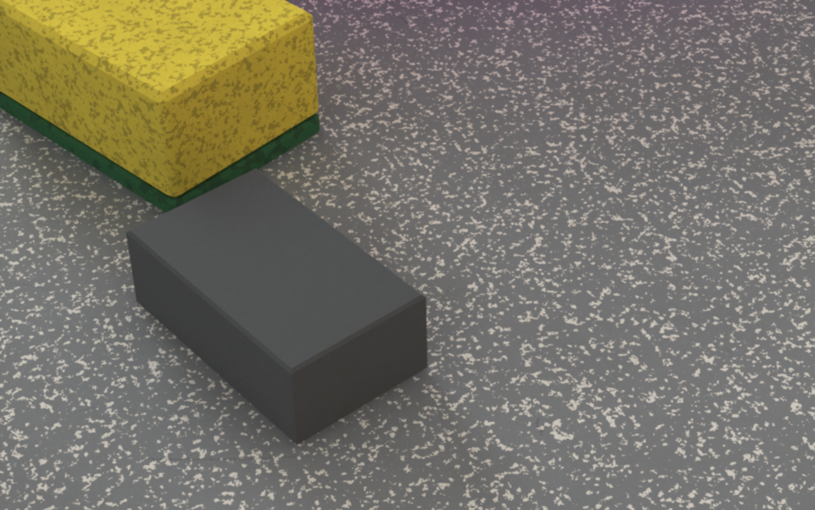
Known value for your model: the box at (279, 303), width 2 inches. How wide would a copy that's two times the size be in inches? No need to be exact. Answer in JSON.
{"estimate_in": 4}
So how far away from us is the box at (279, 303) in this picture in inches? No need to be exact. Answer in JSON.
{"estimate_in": 18}
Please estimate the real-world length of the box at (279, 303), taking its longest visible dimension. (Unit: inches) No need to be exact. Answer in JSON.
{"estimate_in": 3}
